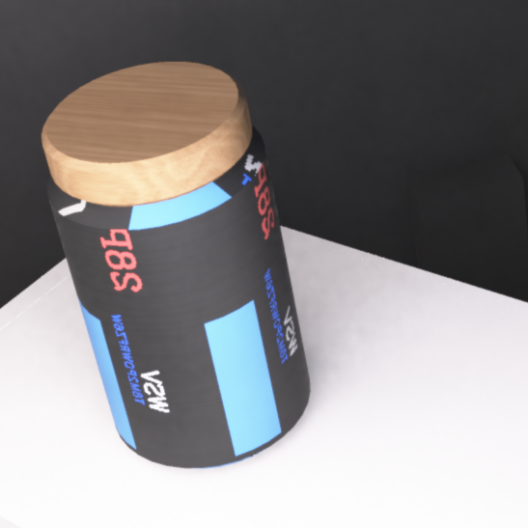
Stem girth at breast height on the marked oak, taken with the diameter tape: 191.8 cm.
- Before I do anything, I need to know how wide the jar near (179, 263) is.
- 6.7 cm
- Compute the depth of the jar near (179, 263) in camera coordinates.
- 44.4 cm
